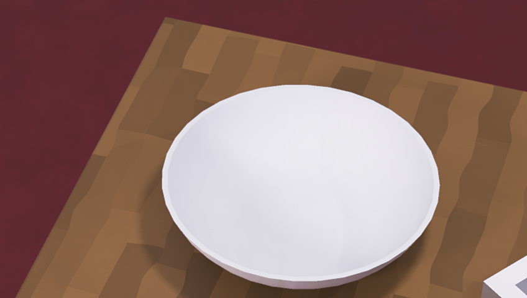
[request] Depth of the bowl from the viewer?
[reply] 42 inches
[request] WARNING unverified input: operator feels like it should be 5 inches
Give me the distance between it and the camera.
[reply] 42 inches
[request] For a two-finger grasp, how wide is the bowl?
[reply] 6 inches
